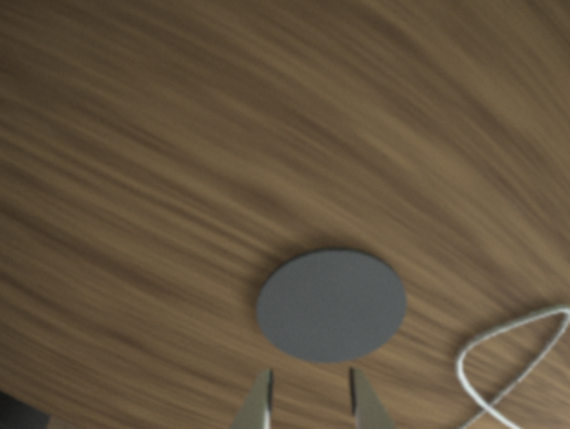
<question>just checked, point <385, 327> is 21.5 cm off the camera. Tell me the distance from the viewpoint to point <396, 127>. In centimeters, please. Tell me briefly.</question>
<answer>Measured from the camera, point <396, 127> is 16.4 cm away.</answer>
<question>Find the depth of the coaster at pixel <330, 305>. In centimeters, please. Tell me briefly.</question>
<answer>The camera is separated from the coaster at pixel <330, 305> by 20.7 cm.</answer>
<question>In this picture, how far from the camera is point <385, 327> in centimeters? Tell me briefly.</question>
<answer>The distance between the lens and point <385, 327> is 21.5 cm.</answer>
